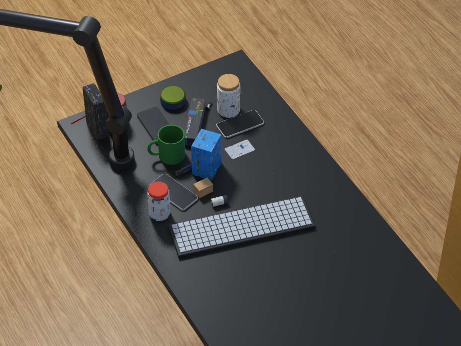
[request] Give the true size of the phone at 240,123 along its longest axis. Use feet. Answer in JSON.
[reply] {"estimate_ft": 0.5}
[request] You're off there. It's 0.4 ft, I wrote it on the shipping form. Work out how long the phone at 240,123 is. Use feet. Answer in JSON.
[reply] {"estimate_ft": 0.4}
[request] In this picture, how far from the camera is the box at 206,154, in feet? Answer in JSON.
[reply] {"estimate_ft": 11.7}
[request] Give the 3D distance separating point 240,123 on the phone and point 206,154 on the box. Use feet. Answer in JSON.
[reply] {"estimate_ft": 0.8}
